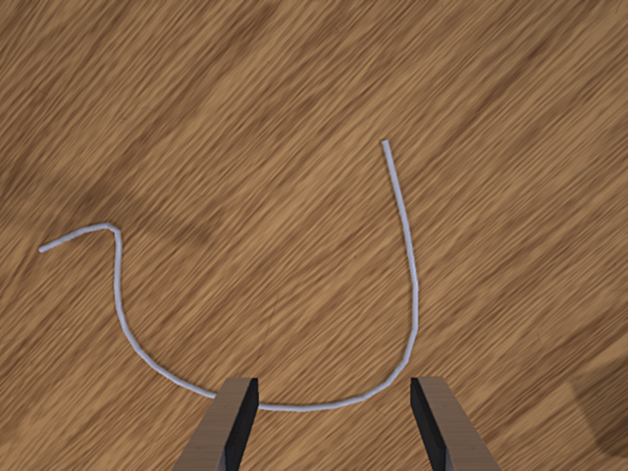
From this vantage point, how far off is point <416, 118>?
238 mm
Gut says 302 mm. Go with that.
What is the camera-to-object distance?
238 mm
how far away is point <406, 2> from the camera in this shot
228 mm
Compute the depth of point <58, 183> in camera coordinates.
260 mm
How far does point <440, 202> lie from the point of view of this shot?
244 mm
